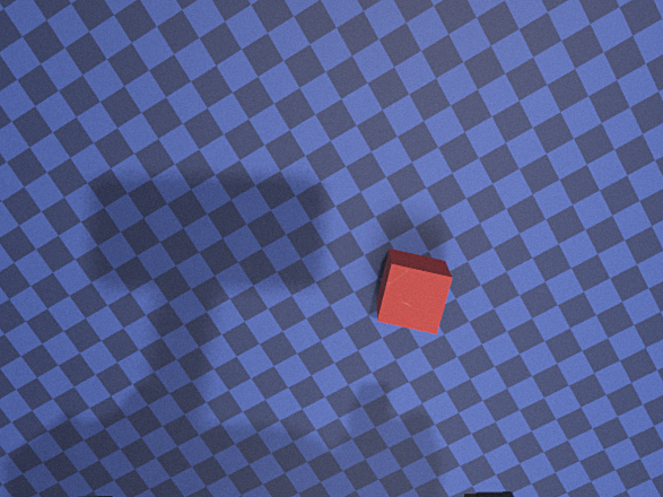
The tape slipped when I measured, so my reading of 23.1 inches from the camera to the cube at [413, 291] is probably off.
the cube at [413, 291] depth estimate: 9.2 inches
